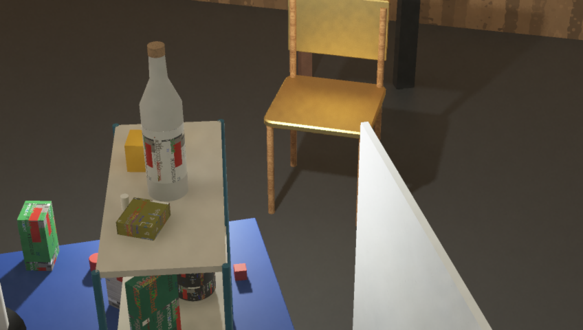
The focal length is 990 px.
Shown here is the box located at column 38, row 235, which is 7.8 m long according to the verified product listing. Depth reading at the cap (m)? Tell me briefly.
Around 1.8 m.
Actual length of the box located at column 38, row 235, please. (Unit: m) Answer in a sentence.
7.8 m can't be right. It looks like about 0.18 m.
